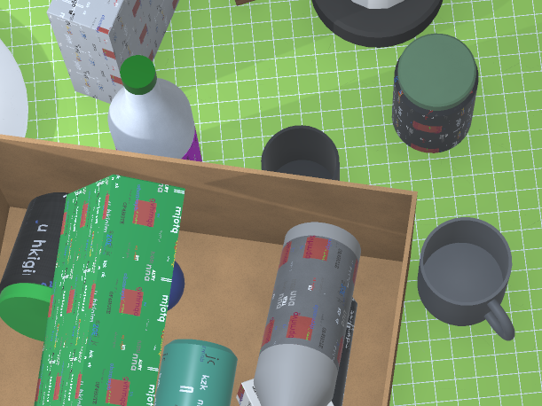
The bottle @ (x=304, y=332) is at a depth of 1.78 m.
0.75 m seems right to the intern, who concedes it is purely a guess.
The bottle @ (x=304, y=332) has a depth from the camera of 1.78 m.
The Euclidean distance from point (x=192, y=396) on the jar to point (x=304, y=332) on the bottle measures 0.18 m.
